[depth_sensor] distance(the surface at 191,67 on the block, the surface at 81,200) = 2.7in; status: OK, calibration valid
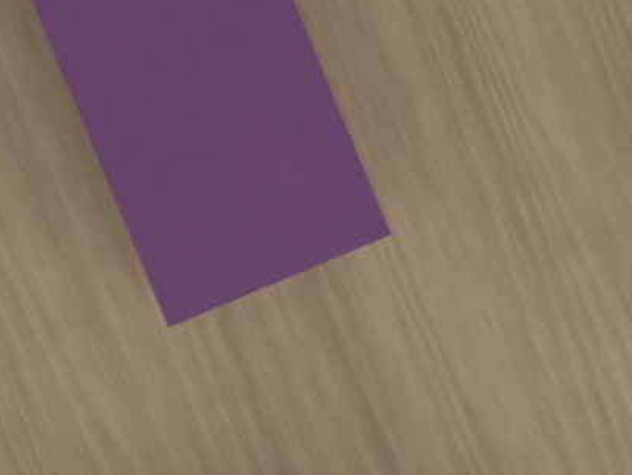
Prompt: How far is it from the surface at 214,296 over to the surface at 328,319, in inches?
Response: About 2.5in

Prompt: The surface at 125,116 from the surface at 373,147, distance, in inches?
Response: About 3in

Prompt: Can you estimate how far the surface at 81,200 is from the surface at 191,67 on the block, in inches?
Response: 2.7in

